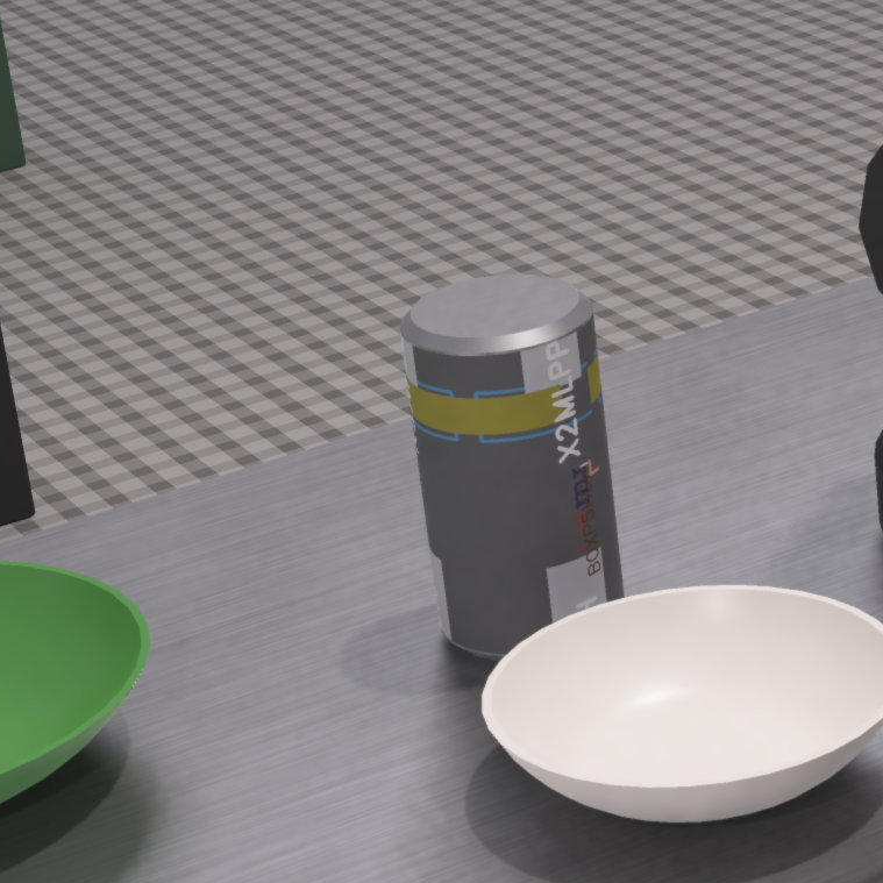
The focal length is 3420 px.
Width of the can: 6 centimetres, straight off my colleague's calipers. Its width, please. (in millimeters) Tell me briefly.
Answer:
60 millimeters, as you mentioned.
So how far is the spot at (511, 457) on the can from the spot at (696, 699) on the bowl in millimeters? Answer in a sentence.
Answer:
I get 96 millimeters.
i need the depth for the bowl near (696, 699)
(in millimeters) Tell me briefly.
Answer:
1063 millimeters from the camera.
